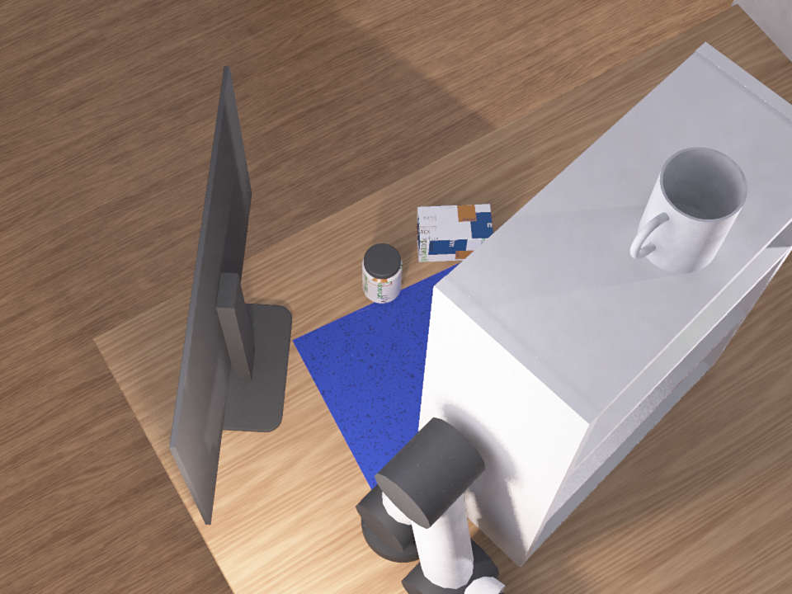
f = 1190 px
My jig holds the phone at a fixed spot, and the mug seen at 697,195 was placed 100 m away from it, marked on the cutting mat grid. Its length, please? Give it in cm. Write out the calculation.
100 m can't be right, so I'll go by the picture.
Depth ≈ 126.0 cm
Opposite edges: (668, 271), (717, 150)
Apparent size = √((717 − 668)² + (271 − 150)²) = 131 px
Real size = depth × apparent size / focal length = 126.0 × 131 / 1190 = 13.9 cm
